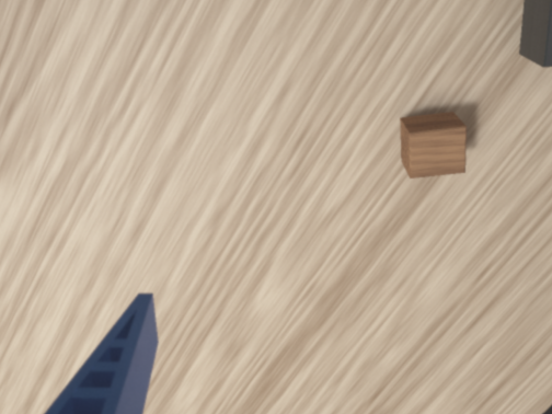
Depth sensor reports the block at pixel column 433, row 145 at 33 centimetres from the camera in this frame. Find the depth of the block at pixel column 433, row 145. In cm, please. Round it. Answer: 33 centimetres
